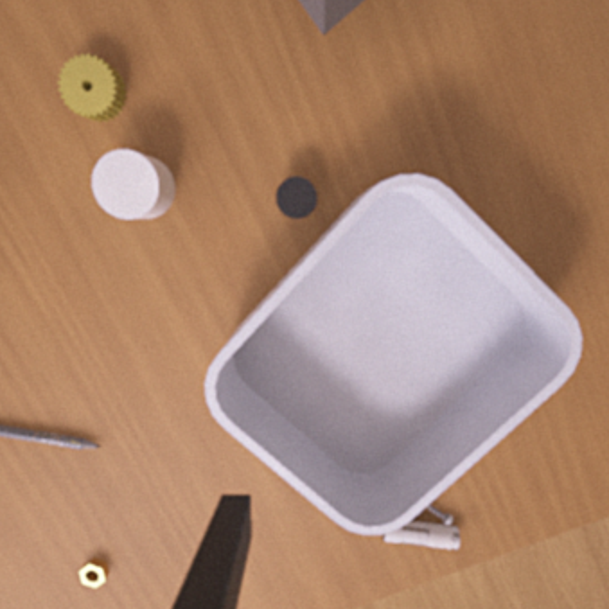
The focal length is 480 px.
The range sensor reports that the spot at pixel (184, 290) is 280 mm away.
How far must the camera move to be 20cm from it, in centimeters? It works out to 8cm.
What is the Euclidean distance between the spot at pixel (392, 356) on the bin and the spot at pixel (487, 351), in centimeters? 5.5cm
